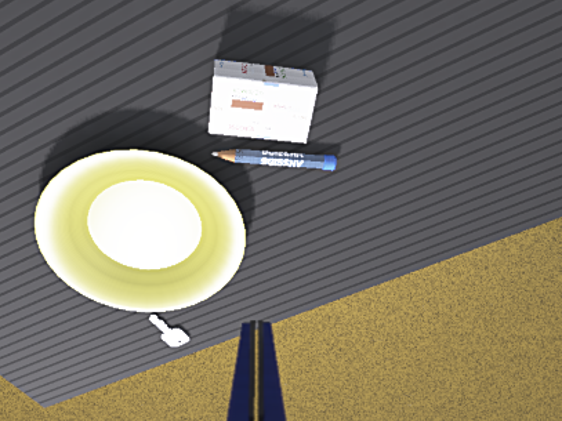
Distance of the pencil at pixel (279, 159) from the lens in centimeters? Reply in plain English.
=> The camera is 34.7 cm from the pencil at pixel (279, 159).
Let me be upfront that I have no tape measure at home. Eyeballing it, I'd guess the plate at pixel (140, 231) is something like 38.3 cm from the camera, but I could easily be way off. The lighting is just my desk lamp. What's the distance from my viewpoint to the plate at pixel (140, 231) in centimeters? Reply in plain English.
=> Roughly 38.1 cm.
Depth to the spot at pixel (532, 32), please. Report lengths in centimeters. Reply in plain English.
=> Depth: 31.9 cm.
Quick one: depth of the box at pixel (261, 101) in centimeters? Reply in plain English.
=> Around 30.1 cm.
